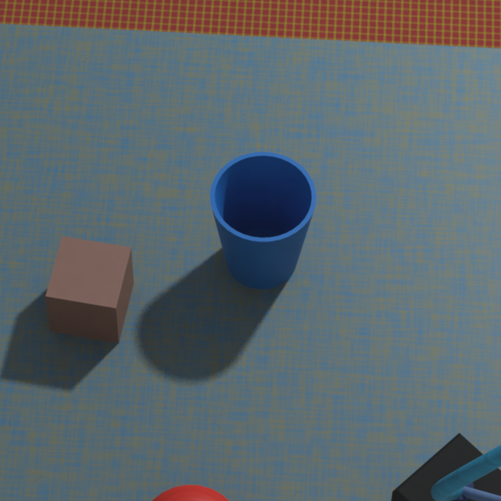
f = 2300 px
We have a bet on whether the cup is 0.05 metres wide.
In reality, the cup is 0.06 metres wide.
